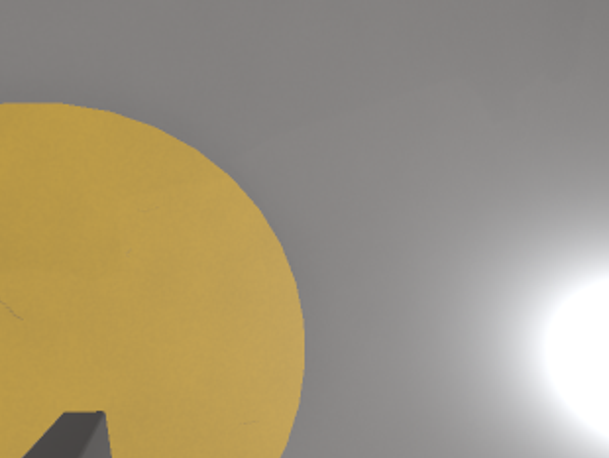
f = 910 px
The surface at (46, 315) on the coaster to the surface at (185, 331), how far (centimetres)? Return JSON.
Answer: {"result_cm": 2.5}
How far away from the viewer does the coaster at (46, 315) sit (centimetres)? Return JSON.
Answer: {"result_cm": 16.8}
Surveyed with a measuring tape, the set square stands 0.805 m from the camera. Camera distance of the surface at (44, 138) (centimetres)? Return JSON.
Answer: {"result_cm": 16.6}
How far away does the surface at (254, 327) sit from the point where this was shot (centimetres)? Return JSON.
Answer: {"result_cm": 18.1}
